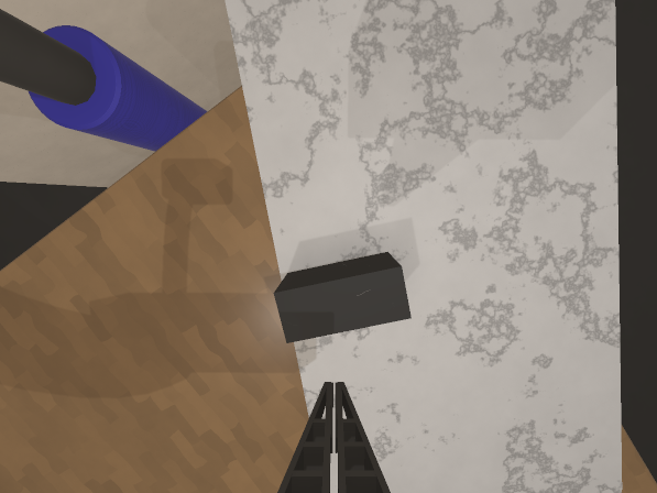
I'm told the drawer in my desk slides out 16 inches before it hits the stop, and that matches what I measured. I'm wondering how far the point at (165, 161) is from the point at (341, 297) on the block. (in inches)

9.1

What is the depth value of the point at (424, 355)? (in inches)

13.7

